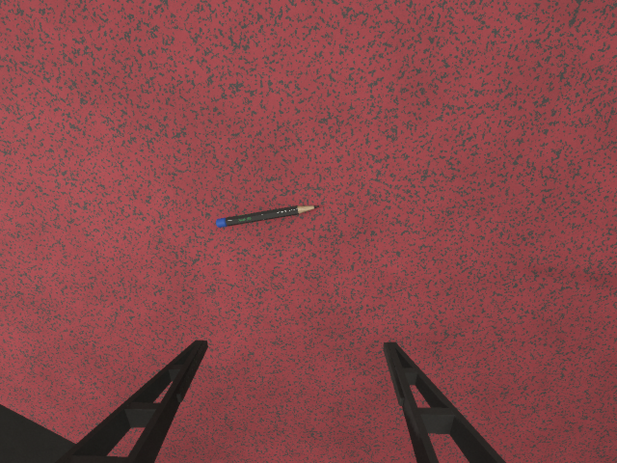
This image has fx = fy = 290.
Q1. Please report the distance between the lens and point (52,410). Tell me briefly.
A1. Roughly 0.331 metres from the viewpoint.

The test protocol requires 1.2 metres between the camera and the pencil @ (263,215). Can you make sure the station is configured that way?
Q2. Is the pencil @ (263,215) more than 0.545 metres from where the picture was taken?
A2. No

